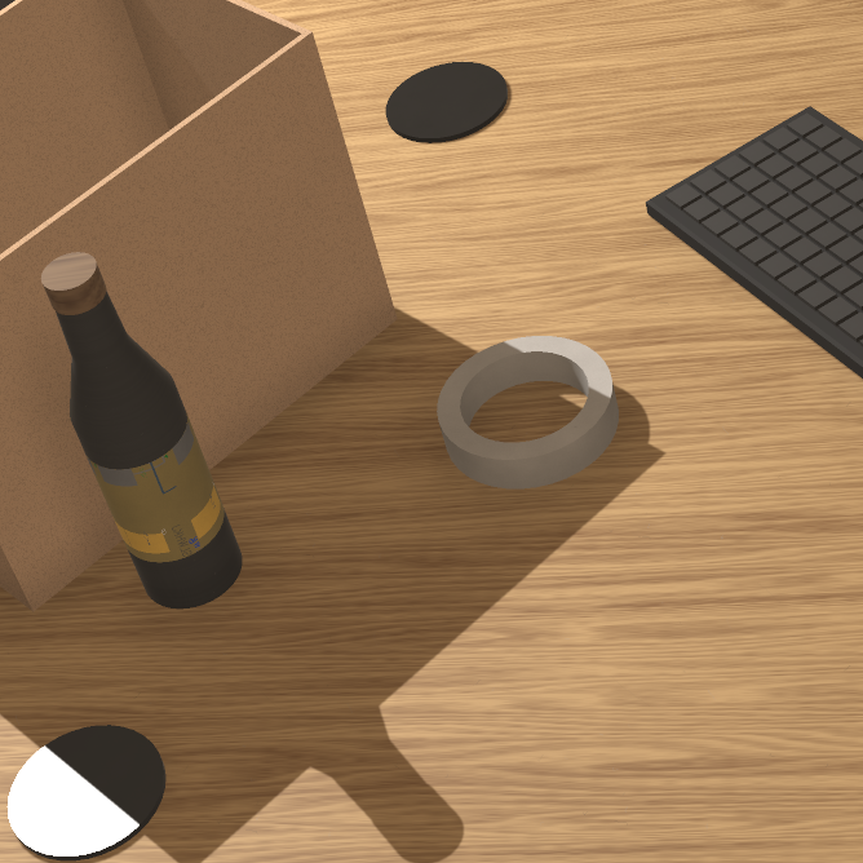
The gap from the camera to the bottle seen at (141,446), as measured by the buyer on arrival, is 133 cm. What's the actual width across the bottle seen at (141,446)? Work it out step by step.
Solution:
Depth ≈ 133.0 cm (from the question)
Opposite edges: (84, 449), (183, 409)
Apparent size = √((183 − 84)² + (449 − 409)²) = 107 px
Focal length ≈ 2390 px
Physical size = depth × apparent size / focal length = 133.0 × 107 / 2390 = 6.0 cm
